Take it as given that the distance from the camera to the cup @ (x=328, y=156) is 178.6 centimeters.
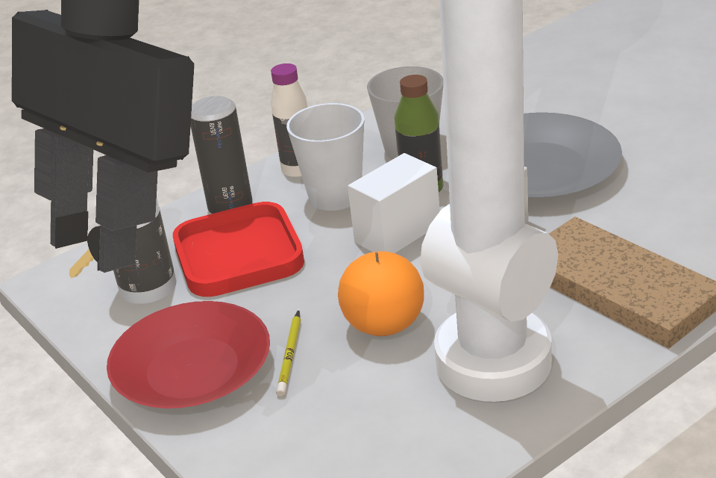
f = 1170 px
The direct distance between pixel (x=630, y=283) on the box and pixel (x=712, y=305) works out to 11 centimeters.
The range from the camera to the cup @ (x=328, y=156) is 178.6 centimeters.
